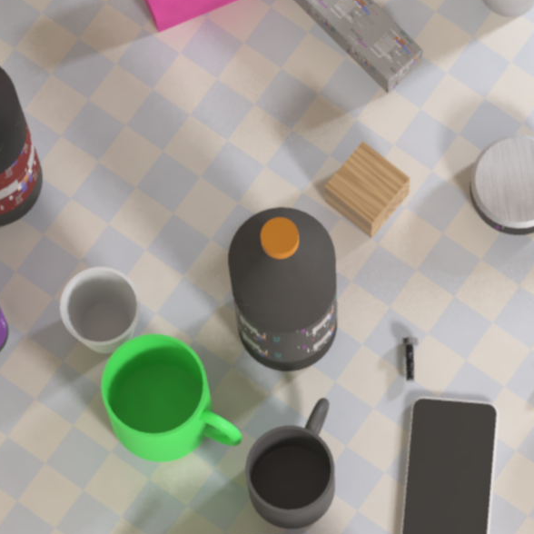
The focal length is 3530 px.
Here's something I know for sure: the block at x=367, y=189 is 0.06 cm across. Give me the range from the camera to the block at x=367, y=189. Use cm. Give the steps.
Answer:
0.06 cm can't be right, so I'll go by the picture.
Real size ≈ 6.0 cm
Edge pixels: (340, 168), (393, 210)
Size in pixels = √((393 - 340)² + (210 - 168)²) = 68 px
Depth = focal length · real size / size in pixels = 3530 · 6.0 / 68 = 311.5 cm
